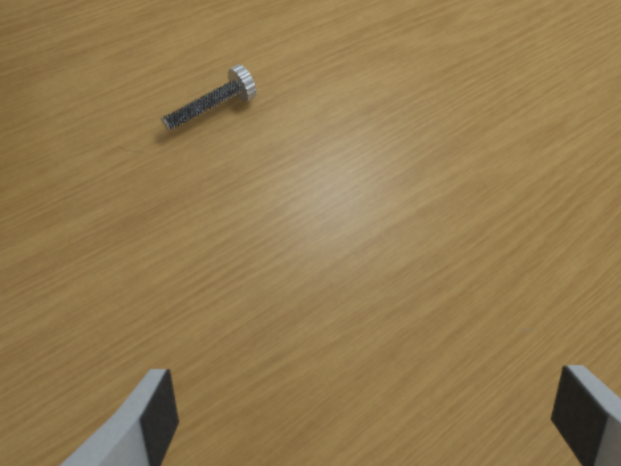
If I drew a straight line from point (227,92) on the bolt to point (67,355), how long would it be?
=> 15.2 cm
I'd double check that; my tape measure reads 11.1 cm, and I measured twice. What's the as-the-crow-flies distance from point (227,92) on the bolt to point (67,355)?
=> 11.1 cm
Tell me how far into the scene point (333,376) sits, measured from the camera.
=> 15.5 cm
